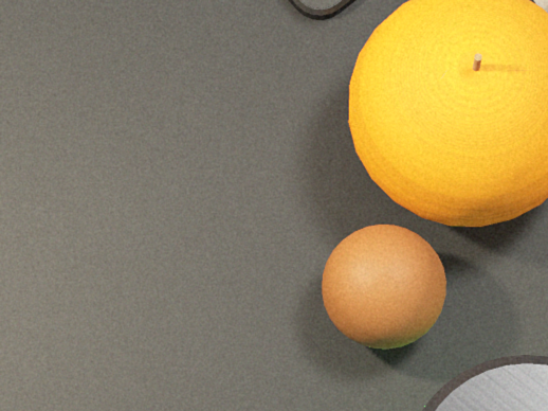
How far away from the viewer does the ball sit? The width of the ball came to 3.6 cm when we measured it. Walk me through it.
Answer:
Physical size ~ 3.6 cm (as stated)
Endpoints: (322, 286), (445, 286)
Apparent size = 445 - 322 = 123 px
Focal length ~ 2520 px
Depth = focal length * physical size / apparent size = 2520 * 3.6 / 123 = 73.8 cm
